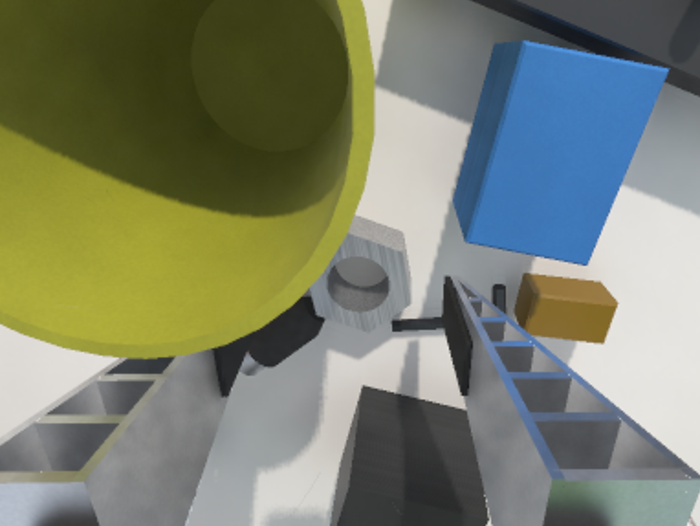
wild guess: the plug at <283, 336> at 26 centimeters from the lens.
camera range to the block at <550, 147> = 11.7 centimeters
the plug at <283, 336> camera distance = 18.6 centimeters
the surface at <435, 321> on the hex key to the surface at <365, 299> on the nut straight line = 3.4 centimeters
